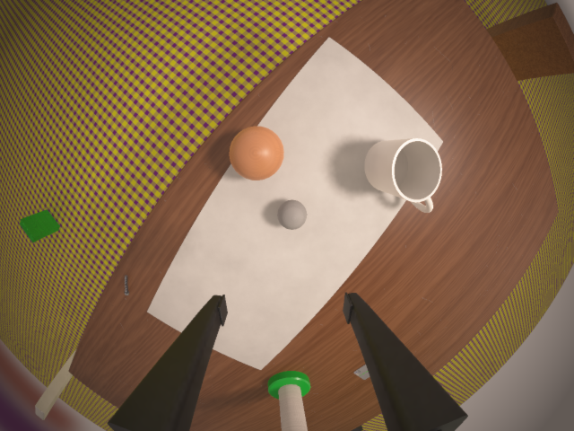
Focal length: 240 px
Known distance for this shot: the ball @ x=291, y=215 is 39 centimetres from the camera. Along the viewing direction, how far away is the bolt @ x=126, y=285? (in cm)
44.3 centimeters.

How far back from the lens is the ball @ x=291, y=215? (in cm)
39 centimeters.

